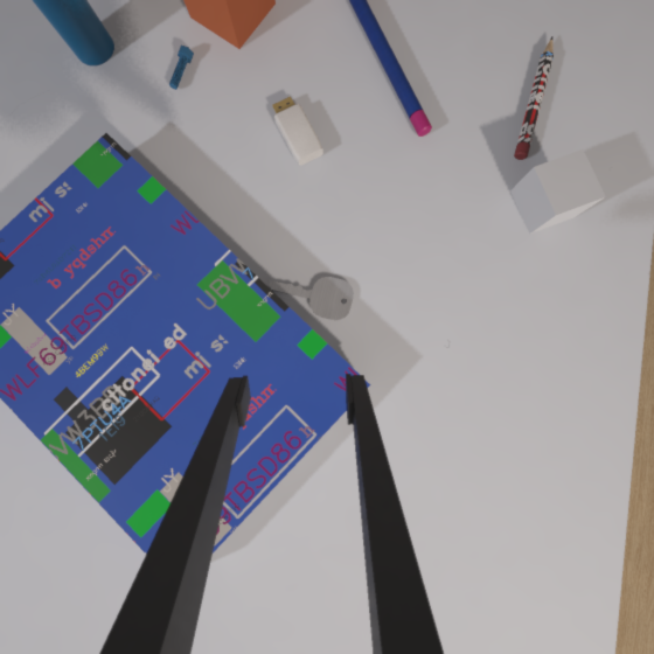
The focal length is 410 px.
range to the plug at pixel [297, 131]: 27.7 cm.
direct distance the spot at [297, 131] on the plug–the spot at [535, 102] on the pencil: 16.3 cm.
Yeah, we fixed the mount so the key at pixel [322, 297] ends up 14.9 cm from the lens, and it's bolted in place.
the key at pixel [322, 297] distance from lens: 14.9 cm.
